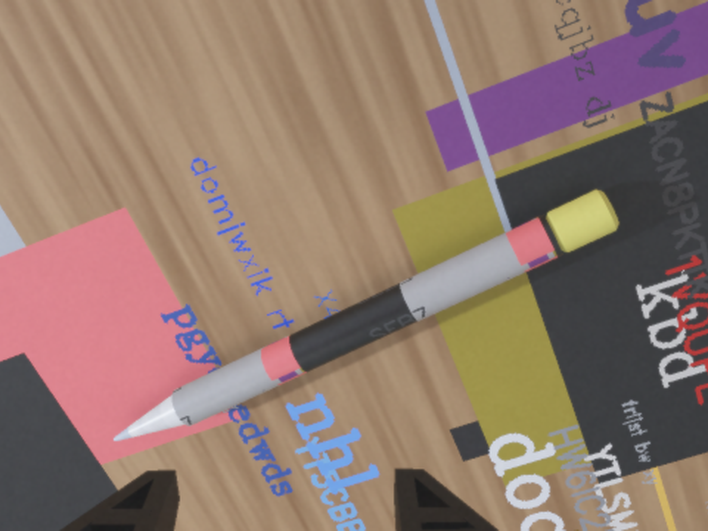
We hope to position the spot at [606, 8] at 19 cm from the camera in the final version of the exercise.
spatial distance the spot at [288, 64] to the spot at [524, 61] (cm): 5
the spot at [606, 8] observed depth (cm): 15
